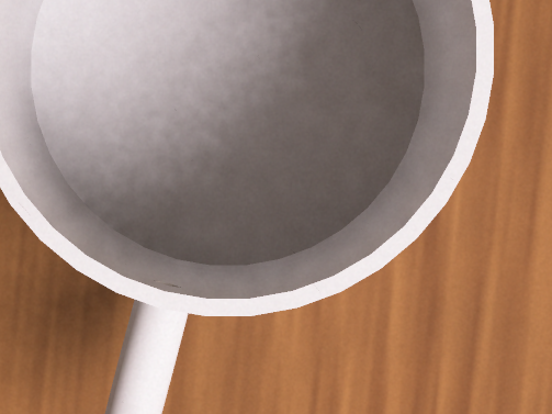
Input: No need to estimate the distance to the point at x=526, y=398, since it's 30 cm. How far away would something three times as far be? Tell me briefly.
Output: That comes to 90 cm.
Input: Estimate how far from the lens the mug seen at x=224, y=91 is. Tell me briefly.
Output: The depth is 29.4 cm.
